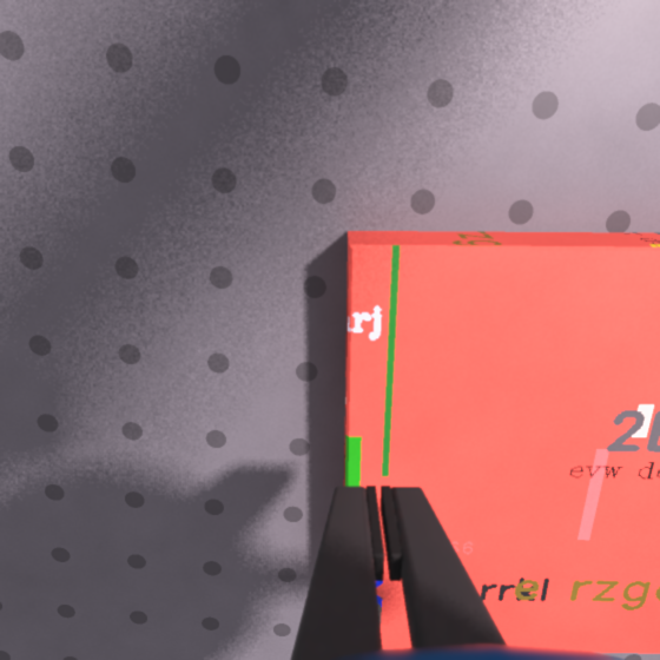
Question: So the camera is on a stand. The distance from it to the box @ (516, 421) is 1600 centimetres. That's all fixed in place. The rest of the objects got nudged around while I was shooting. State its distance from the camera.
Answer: It looks closer to 13.9 centimetres, so I'd double-check that 1600 centimetres.

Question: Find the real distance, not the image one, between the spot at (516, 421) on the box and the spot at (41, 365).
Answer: 13.7 centimetres

